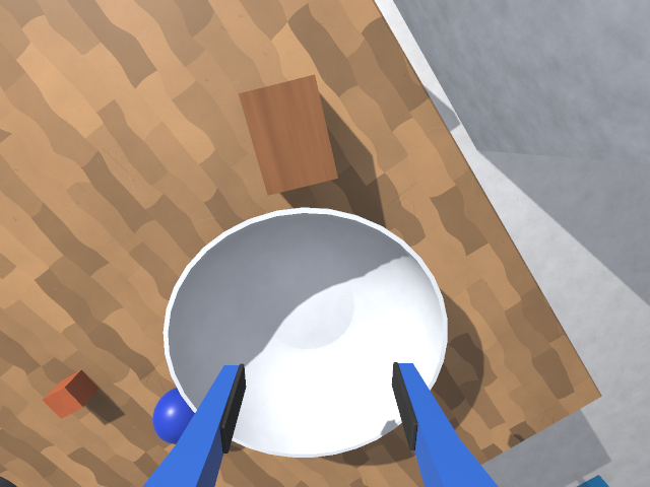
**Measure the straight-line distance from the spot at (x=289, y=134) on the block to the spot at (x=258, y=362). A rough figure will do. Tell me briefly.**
Looks like 18 centimeters.

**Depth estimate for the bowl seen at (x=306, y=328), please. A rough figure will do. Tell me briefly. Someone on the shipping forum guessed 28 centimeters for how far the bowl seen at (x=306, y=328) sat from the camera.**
29 centimeters.

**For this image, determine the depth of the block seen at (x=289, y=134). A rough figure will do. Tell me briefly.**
Estimated at 21 centimeters.

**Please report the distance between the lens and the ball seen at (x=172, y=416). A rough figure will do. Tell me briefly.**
Looks like 27 centimeters.

